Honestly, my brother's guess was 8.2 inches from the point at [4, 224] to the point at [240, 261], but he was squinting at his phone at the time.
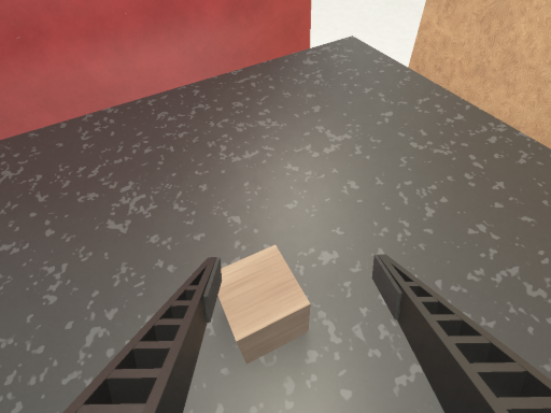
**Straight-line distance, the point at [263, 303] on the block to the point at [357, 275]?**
Roughly 3.7 inches

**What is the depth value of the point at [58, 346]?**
Roughly 9.1 inches

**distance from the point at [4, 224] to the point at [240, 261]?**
Roughly 10.1 inches

